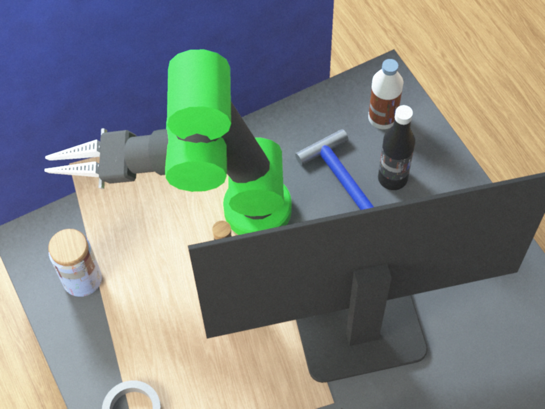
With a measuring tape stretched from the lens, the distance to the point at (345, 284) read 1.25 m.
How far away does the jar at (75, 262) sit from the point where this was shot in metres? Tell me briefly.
That's 1.35 m.

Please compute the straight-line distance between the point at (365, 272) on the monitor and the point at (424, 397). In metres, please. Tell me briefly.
It comes to 0.25 m.

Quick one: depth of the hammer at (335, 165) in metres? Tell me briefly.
It's 1.51 m away.

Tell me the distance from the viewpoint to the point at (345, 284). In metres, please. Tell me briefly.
That's 1.25 m.

